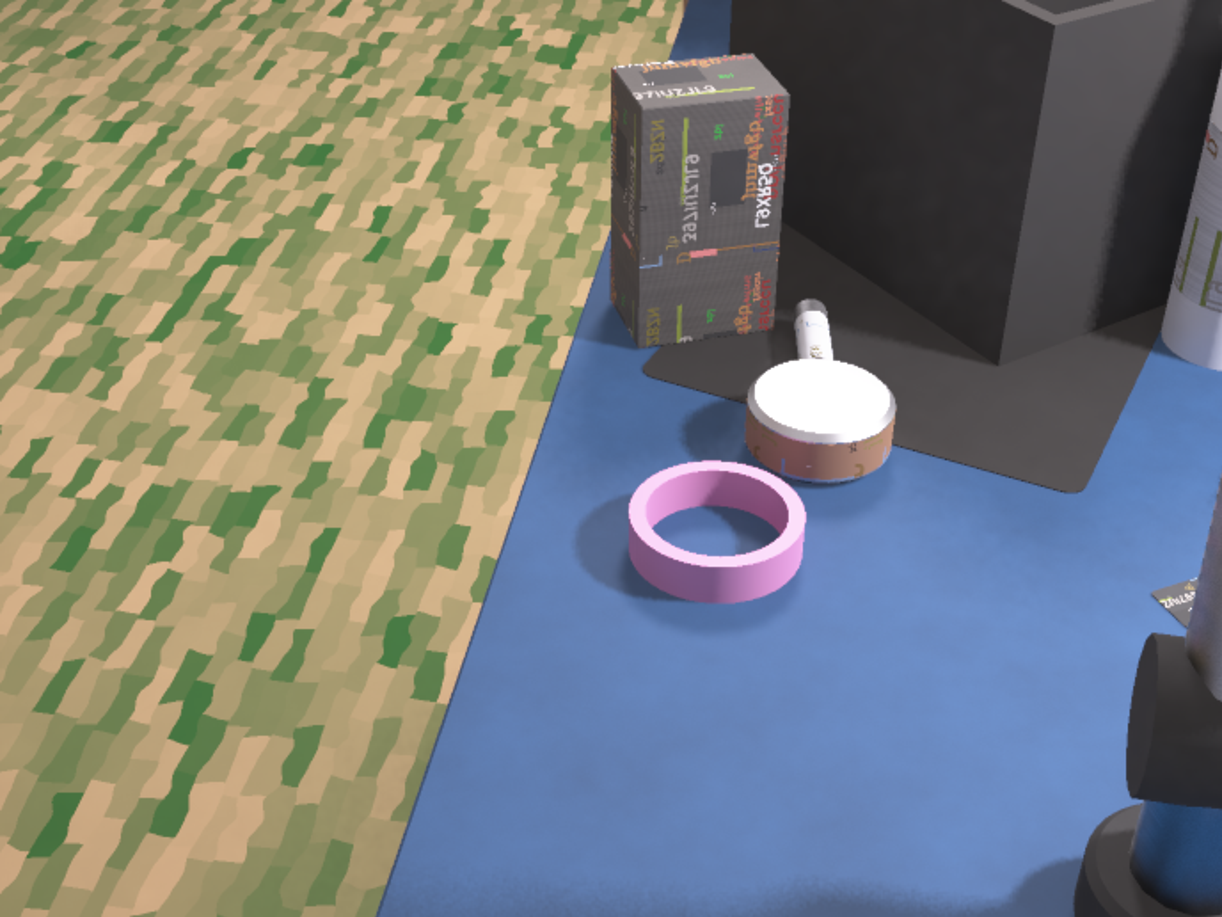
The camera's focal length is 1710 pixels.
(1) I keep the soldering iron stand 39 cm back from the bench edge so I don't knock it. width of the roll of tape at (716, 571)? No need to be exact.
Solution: roughly 9 cm
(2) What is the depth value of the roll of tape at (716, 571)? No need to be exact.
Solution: roughly 87 cm
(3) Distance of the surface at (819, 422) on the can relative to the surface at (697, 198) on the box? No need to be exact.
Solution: roughly 17 cm
